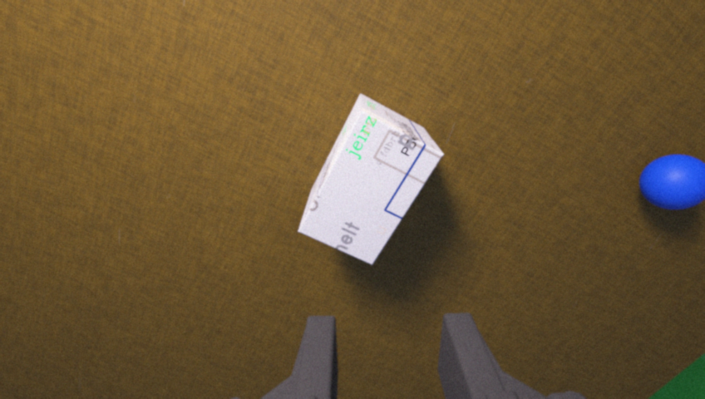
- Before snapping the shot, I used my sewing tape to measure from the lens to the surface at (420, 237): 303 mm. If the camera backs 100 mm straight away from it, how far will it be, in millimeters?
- 403 mm
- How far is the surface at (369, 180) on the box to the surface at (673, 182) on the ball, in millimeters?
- Roughly 214 mm
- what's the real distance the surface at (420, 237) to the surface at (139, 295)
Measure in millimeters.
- Roughly 267 mm
